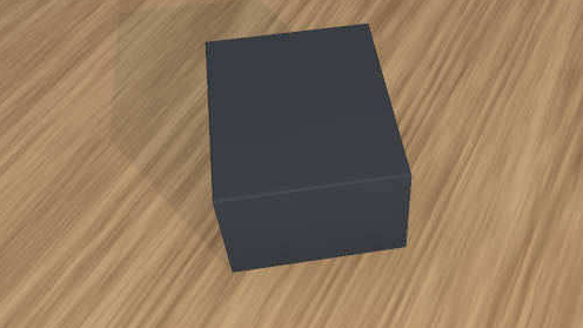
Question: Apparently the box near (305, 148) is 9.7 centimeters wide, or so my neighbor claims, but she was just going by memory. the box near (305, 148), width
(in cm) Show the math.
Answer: Distance from the camera ≈ 24.8 cm
Edges: (211, 158), (400, 135)
Size in the image = √((400 - 211)² + (158 - 135)²) = 190 px
Focal length ≈ 690 px
Real size = distance from the camera · size in the image / focal length = 24.8 · 190 / 690 = 6.8 cm
